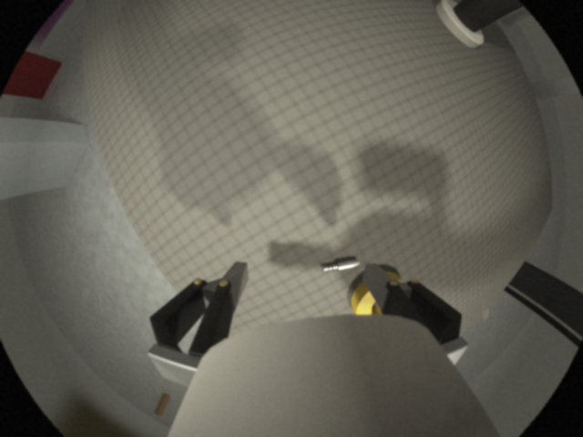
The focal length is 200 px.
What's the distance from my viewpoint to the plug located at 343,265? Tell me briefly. Around 173mm.
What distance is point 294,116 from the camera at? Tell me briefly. The camera is 151mm from point 294,116.
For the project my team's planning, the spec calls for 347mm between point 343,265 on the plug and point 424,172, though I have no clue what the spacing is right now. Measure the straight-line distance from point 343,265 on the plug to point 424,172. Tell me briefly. Straight line: 125mm.
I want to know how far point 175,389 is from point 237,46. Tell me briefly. Somewhere around 2398mm.
